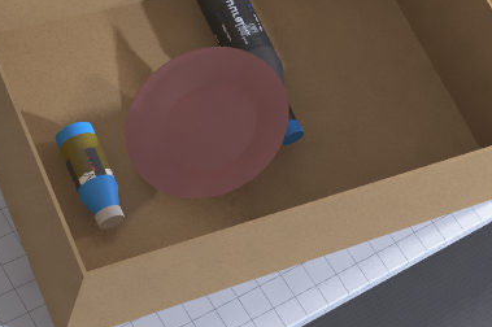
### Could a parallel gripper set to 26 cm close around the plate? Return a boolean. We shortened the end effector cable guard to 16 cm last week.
True

